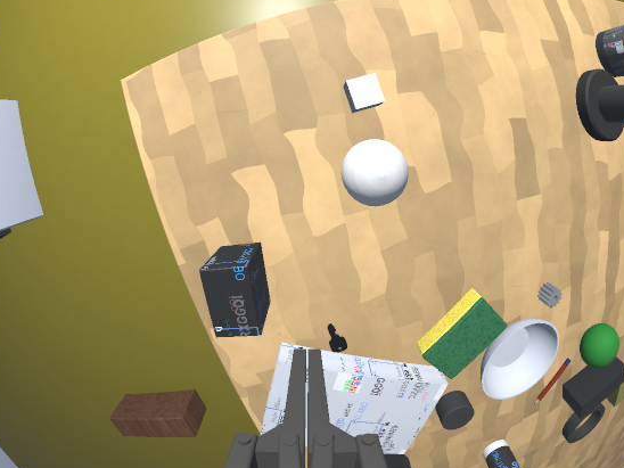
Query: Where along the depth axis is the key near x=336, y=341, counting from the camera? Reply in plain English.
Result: Relative to the camera, the key near x=336, y=341 sits at a depth of 333 mm.
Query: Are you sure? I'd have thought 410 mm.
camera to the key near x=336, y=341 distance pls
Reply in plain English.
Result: The key near x=336, y=341 is at a depth of 333 mm.
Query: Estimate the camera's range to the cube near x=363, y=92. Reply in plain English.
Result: Along the camera's viewing axis, the cube near x=363, y=92 is 247 mm out.
